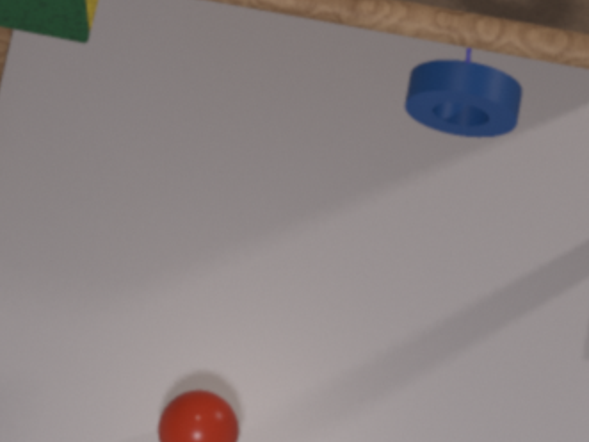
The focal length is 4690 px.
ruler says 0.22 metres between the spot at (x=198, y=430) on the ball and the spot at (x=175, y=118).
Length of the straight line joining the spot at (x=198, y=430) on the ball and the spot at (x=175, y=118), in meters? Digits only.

0.22

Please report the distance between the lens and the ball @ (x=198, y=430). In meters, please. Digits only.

2.73

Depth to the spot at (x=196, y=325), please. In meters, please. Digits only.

2.8

